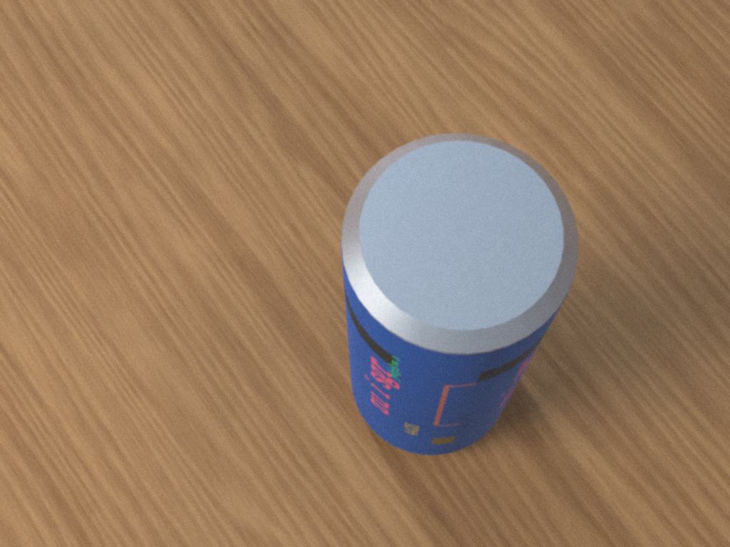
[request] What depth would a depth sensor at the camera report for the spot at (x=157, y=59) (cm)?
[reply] roughly 39.7 cm
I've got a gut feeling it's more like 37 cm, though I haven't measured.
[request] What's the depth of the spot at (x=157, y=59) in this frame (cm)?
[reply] roughly 39.7 cm
